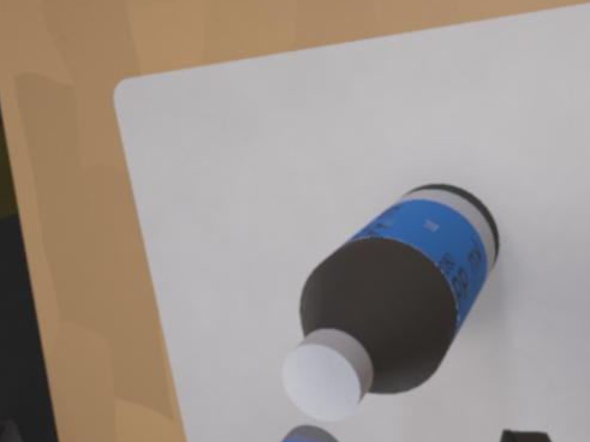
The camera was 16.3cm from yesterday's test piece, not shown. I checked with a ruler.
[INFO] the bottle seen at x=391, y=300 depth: 25.6cm
